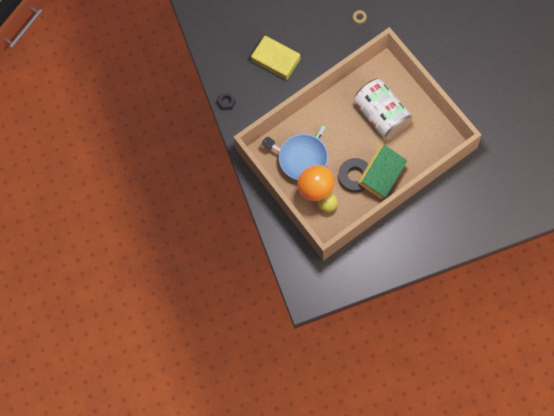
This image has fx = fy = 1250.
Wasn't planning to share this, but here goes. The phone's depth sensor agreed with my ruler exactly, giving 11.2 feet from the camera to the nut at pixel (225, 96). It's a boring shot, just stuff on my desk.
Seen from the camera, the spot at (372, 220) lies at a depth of 10.7 feet.
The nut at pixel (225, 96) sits 11.2 feet from the camera.
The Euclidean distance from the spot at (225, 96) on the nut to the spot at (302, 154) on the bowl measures 0.9 feet.
